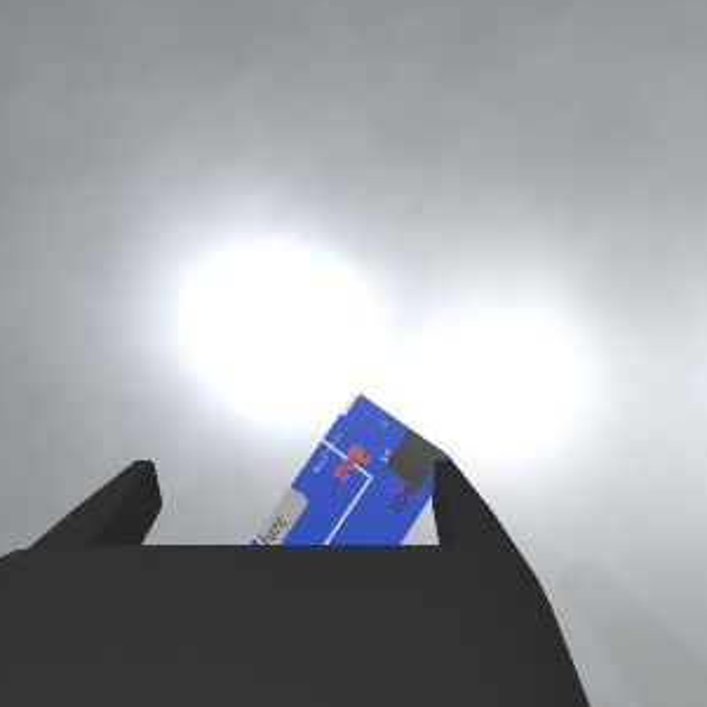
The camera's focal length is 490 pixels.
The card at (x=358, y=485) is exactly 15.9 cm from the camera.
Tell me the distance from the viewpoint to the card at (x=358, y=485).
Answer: 15.9 cm
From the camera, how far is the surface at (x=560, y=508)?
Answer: 14.2 cm
